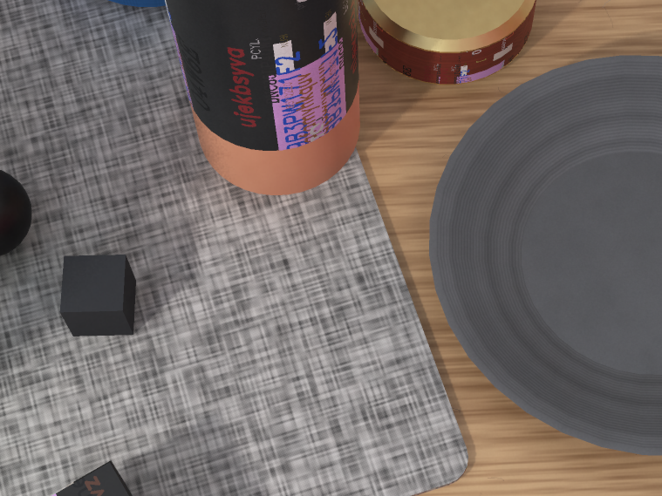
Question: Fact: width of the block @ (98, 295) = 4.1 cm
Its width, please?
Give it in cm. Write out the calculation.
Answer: True size ≈ 4.1 cm, as given
No estimate is needed, so the answer is 4.1 cm.
